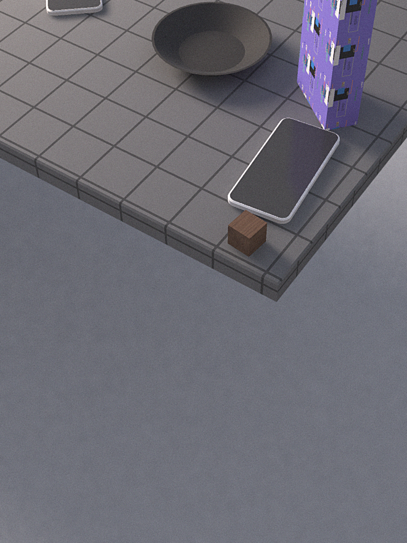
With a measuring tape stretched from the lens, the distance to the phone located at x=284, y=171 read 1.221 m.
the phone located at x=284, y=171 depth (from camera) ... 1.221 m.
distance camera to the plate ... 1.417 m.
